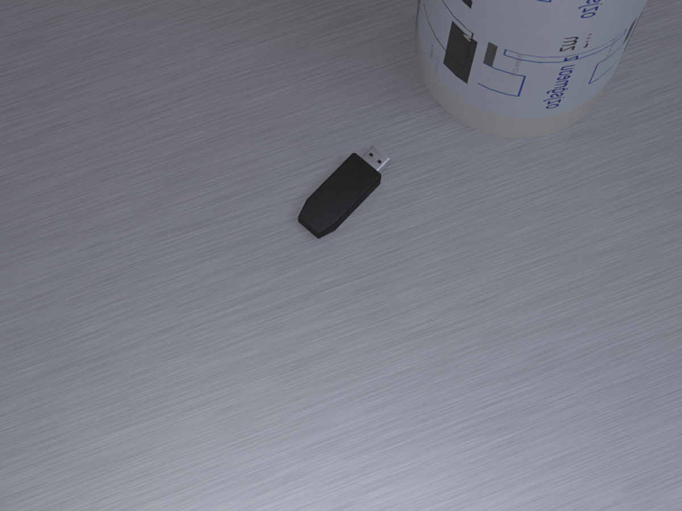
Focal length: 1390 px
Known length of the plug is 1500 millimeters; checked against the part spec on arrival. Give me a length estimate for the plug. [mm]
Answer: That 1500 millimeters doesn't fit this picture. I'd estimate 37 millimeters.
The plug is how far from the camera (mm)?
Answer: 447 millimeters
